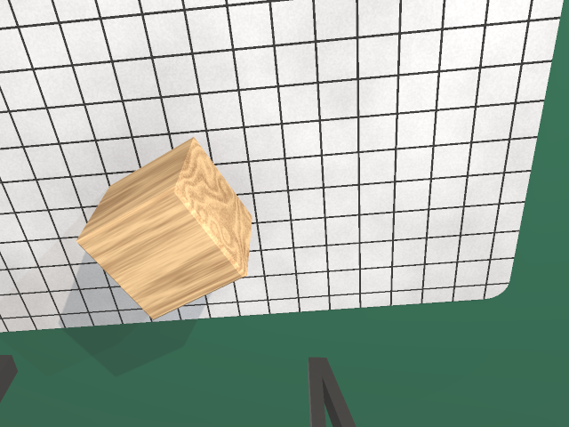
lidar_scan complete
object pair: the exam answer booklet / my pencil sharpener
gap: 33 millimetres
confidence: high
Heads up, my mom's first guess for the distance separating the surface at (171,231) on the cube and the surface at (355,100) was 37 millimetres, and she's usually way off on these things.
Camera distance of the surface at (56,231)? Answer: The surface at (56,231) sits about 200 millimetres away.
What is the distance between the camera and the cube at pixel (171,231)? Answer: That's 153 millimetres.
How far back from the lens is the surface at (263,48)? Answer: It's roughly 163 millimetres from the lens.
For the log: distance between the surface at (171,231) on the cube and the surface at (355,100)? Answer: Roughly 77 millimetres.
